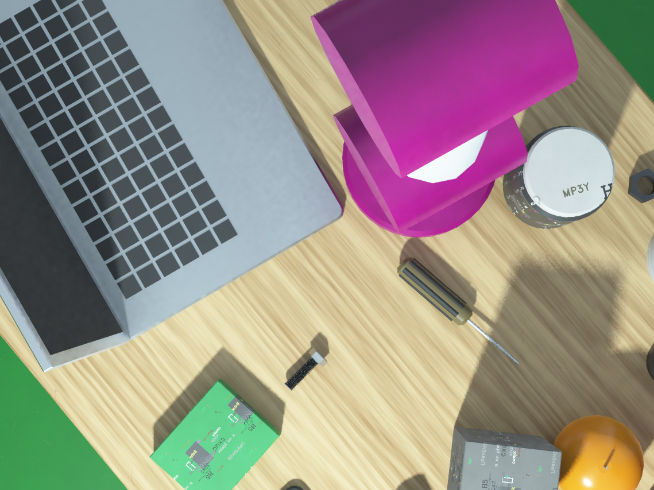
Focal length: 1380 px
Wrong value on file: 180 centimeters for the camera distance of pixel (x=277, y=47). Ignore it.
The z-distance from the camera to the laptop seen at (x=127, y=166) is 119.4 centimeters.
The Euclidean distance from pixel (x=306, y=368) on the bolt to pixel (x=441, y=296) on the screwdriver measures 13.1 centimeters.
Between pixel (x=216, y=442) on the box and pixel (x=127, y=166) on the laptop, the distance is 24.9 centimeters.
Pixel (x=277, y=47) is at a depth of 120.9 centimeters.
